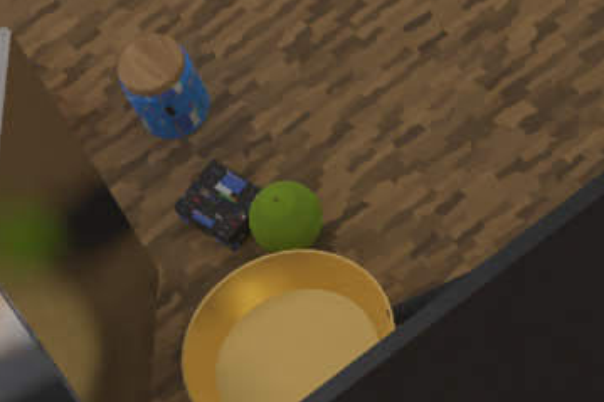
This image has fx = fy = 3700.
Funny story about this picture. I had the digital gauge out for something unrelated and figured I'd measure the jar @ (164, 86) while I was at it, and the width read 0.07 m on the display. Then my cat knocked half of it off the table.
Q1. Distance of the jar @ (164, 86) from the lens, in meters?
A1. The jar @ (164, 86) has a depth from the camera of 3.56 m.

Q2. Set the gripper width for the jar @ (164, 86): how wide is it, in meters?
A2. The physical width of the jar @ (164, 86) comes out to 0.07 m.

